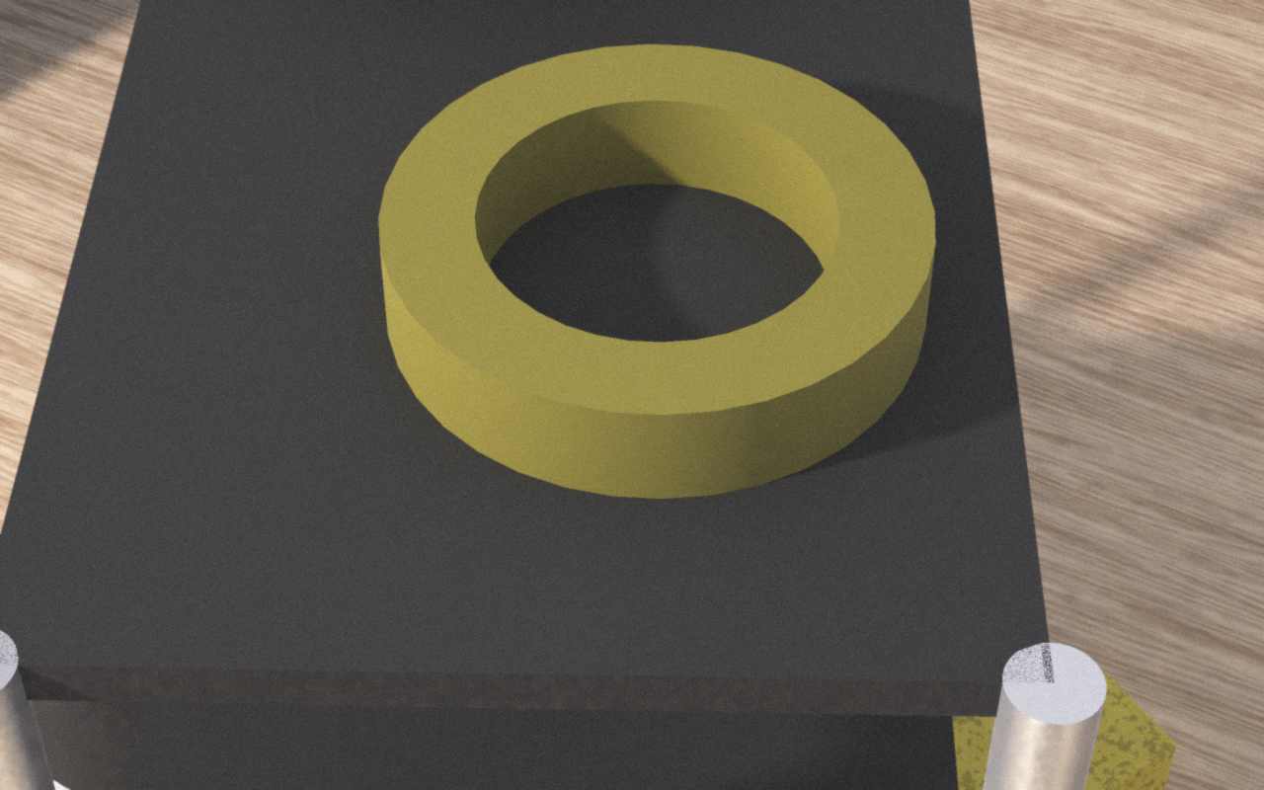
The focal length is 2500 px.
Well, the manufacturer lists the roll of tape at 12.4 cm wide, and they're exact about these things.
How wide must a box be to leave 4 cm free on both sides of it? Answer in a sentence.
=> Going by the figure you gave, it's 20.4 cm.
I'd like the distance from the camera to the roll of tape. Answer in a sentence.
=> The distance from the camera to the roll of tape is 53.7 cm.
